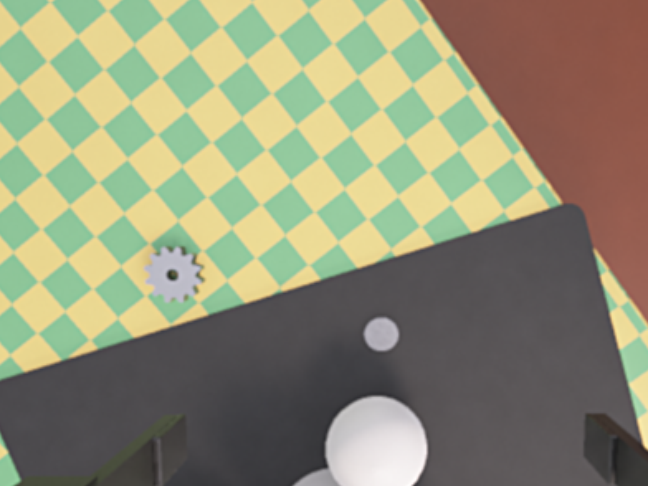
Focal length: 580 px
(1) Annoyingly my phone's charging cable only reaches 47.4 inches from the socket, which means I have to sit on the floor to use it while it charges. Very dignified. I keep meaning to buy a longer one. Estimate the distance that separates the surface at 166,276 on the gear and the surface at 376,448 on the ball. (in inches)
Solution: 7.2 inches
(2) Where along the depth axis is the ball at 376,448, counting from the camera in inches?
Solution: 13.5 inches
